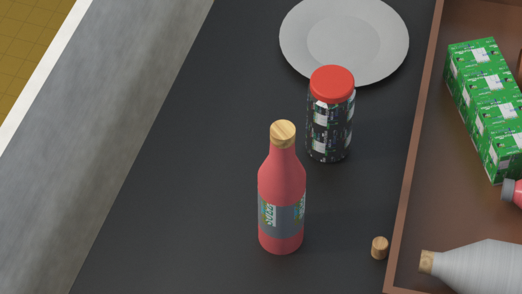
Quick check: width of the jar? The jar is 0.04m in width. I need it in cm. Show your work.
Real size ≈ 4.0 cm (your figure)
So the width is 4.0 cm.
